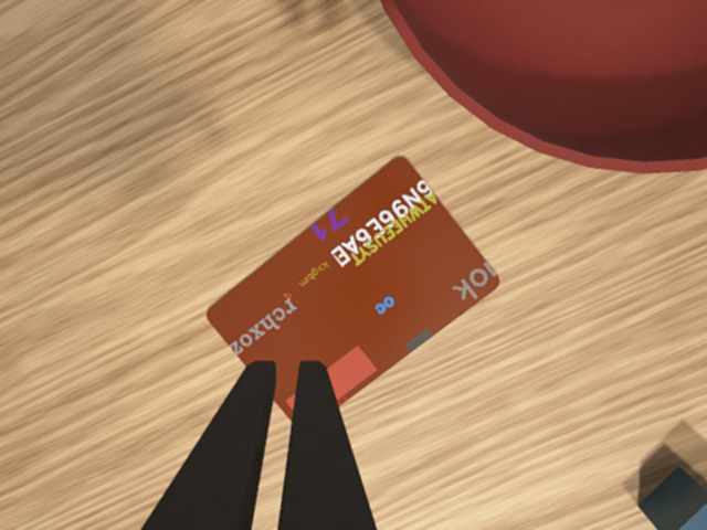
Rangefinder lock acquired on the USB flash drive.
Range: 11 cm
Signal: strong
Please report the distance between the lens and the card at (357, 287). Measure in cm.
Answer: Around 18 cm.
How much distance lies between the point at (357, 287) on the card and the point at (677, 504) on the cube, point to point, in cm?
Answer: Around 12 cm.
